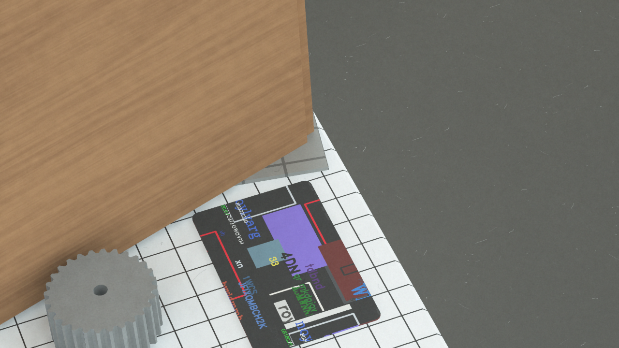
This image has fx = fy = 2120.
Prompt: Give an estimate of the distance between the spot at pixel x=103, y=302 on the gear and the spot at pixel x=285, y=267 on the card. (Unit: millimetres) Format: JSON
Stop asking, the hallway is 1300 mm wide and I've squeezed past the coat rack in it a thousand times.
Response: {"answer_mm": 82}

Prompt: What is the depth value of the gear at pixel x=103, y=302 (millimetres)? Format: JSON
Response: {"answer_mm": 841}

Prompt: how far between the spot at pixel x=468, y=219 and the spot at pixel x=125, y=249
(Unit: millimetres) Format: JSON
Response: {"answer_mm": 1322}

